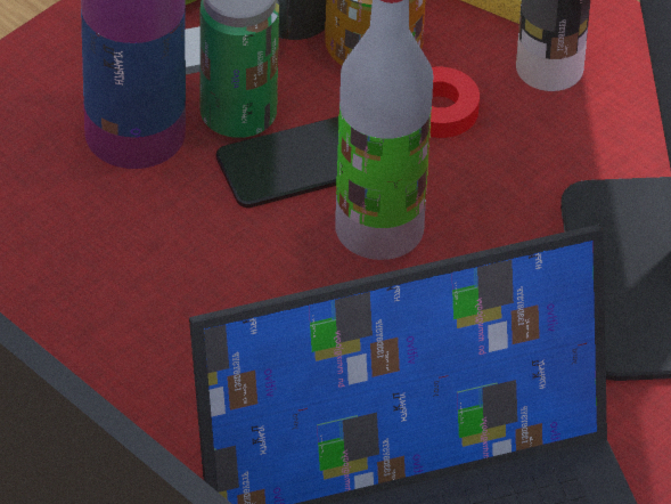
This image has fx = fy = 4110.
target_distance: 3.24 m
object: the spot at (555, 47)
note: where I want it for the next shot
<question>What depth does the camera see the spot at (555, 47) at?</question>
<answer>3.58 m</answer>
